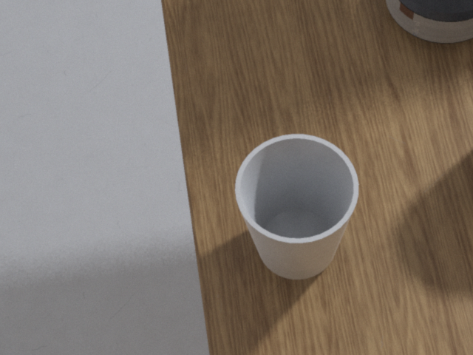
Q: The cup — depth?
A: roughly 763 mm
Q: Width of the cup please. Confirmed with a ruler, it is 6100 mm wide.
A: It looks closer to 73 mm, so I'd double-check that 6100 mm.
